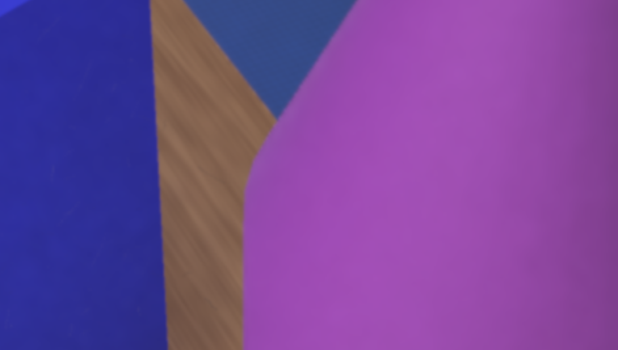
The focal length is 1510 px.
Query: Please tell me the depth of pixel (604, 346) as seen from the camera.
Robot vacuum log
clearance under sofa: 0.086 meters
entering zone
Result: 0.19 meters
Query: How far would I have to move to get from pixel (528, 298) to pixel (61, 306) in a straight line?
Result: 0.17 meters
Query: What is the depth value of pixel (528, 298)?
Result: 0.19 meters
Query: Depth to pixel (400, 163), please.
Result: 0.19 meters
